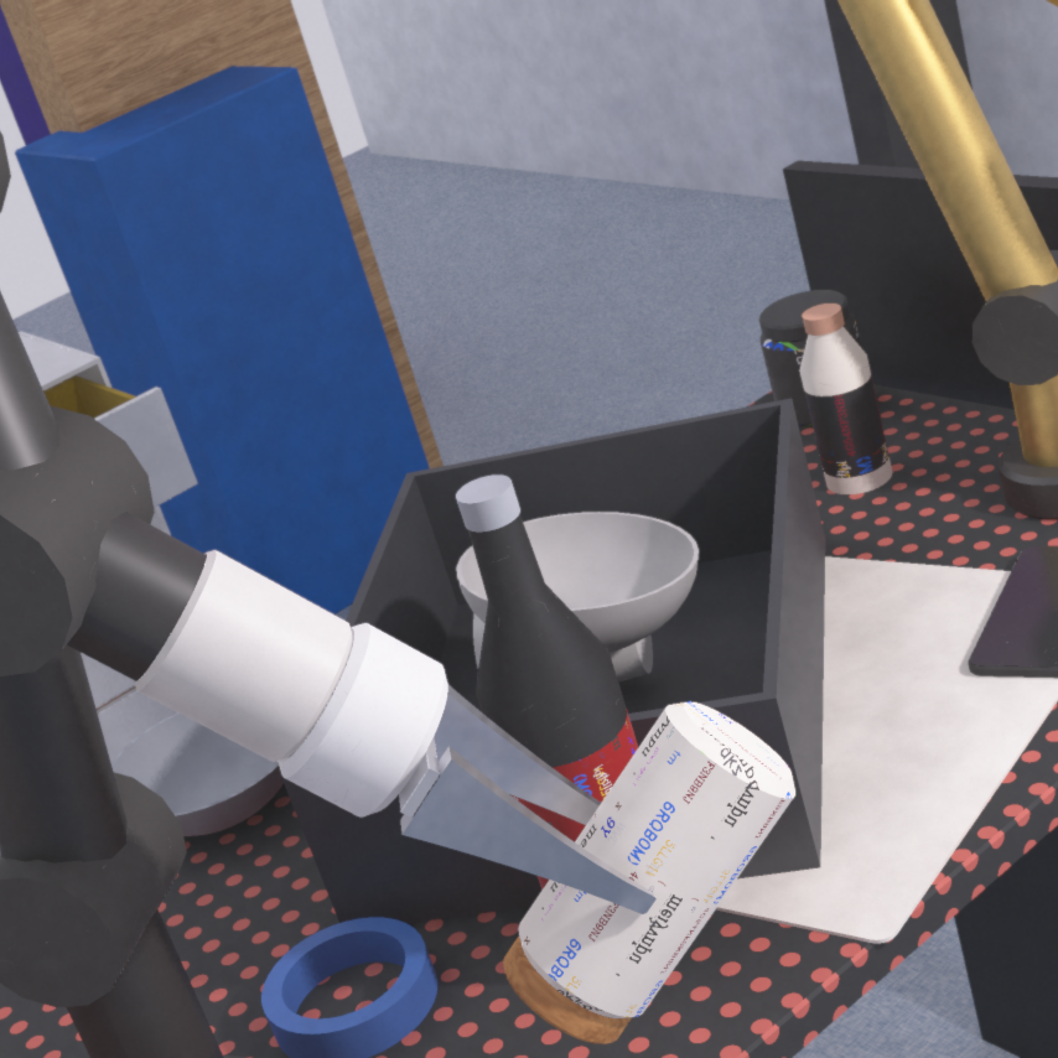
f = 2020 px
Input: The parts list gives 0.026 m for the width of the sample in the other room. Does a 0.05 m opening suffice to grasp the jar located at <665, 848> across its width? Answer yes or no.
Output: no
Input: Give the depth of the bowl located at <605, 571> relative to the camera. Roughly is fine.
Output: approximately 1.38 m
